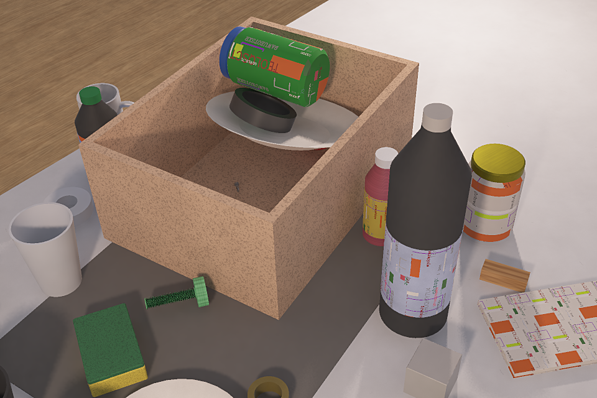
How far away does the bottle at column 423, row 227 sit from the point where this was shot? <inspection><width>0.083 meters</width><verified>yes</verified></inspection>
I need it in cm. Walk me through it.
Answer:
Actual span ≈ 8.3 cm (as stated)
Edge pixels: (386, 216), (463, 223)
Span in pixels = √((463 - 386)² + (223 - 216)²) = 77 px
Focal length ≈ 730 px
Distance = focal length × actual span / span in pixels = 730 × 8.3 / 77 = 78.7 cm
